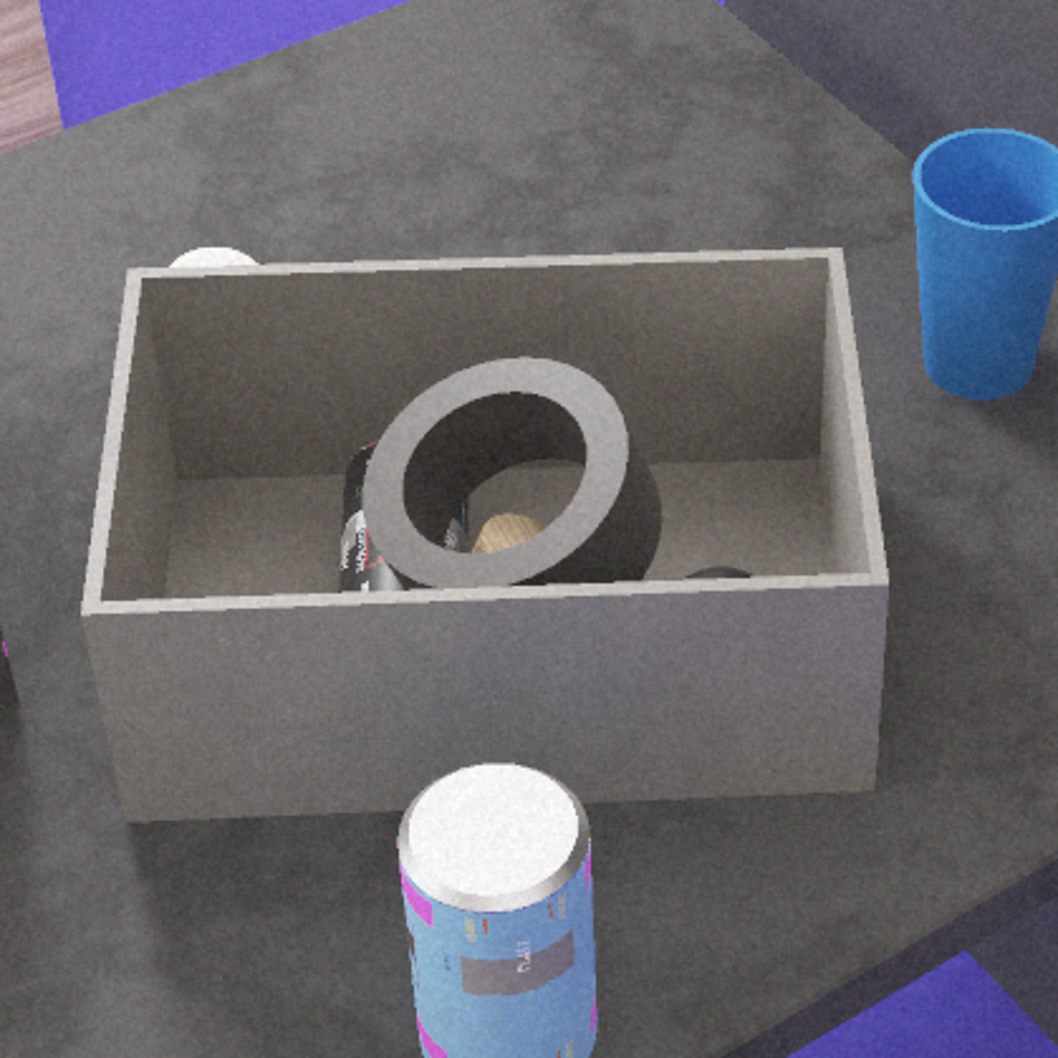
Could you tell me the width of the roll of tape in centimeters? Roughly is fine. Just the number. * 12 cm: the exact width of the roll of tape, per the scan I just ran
12

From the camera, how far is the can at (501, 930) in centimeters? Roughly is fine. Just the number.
102

